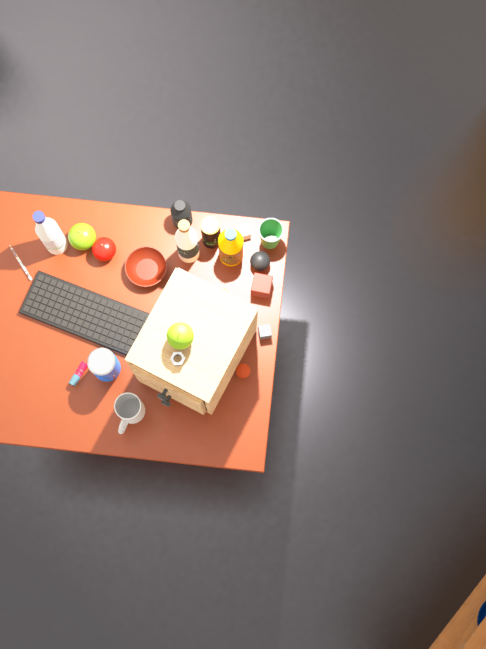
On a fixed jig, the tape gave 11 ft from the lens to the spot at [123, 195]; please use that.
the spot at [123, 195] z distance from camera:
11 ft.
